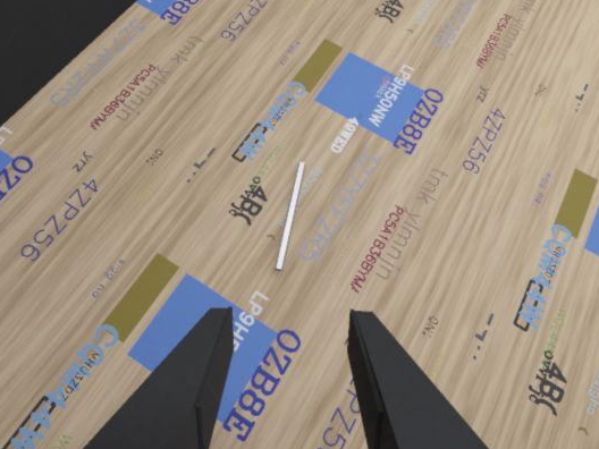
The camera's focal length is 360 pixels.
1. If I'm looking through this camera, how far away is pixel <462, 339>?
Close to 19.4 centimetres.
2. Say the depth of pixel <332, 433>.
Close to 17.5 centimetres.
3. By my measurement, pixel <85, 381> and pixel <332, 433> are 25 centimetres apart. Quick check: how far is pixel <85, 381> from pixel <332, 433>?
From what you told me, 25 centimetres.
